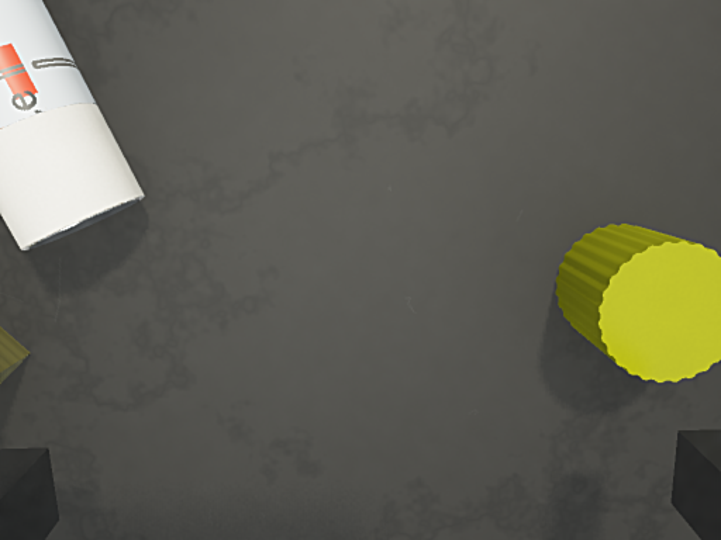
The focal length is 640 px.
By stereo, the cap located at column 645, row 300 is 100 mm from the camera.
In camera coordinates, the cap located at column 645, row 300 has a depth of 100 mm.
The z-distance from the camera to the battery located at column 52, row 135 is 96 mm.
